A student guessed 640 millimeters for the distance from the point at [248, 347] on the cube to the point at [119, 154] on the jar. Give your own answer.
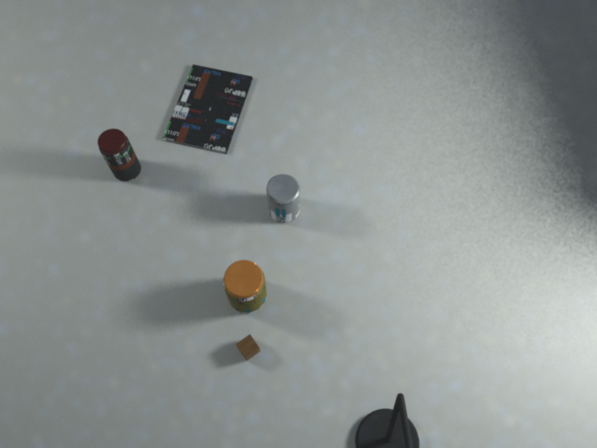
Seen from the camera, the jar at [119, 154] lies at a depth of 1251 millimeters.
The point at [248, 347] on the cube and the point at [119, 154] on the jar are 513 millimeters apart.
